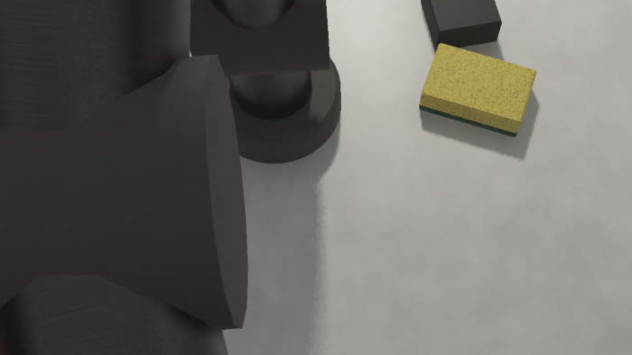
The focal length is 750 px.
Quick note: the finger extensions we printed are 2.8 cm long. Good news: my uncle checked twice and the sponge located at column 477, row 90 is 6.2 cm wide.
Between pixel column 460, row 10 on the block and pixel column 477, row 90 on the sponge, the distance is 8.1 cm.
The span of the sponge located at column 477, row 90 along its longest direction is 8.9 cm.
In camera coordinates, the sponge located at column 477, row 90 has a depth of 65.4 cm.
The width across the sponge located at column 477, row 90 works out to 6.2 cm.
